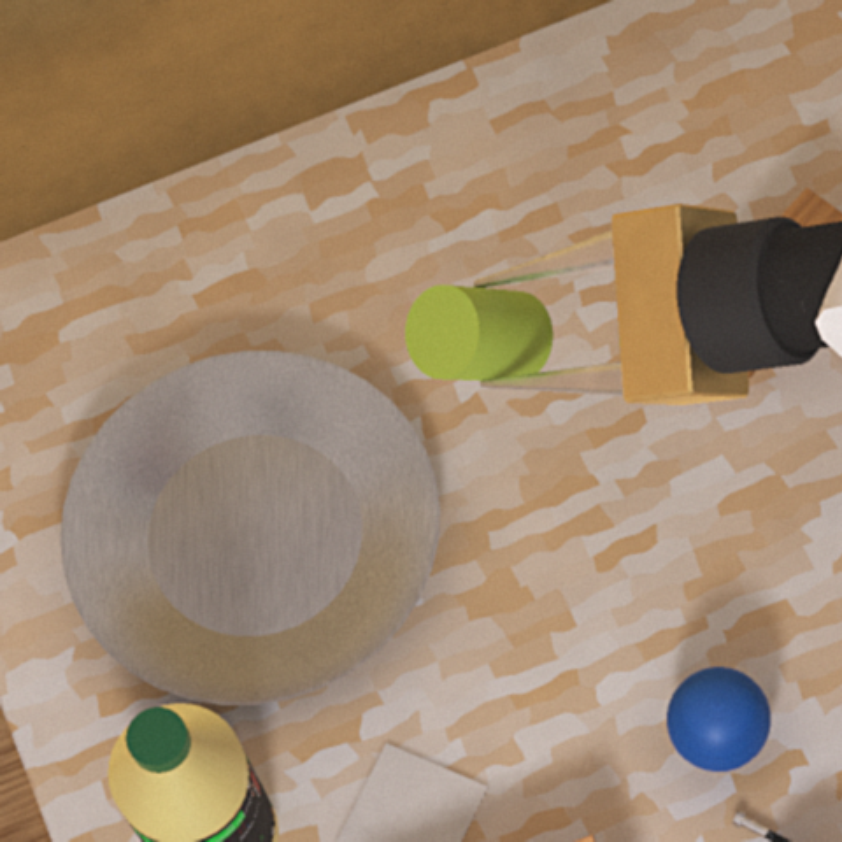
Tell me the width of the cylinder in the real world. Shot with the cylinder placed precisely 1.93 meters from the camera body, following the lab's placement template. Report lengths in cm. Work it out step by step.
Distance = 193.0 cm (from the question)
Edge pixels: (478, 288), (478, 379)
Size in pixels = 379 − 288 = 91 px
Focal length ≈ 3190 px
Actual size = distance × size in pixels / focal length = 193.0 × 91 / 3190 = 5.5 cm
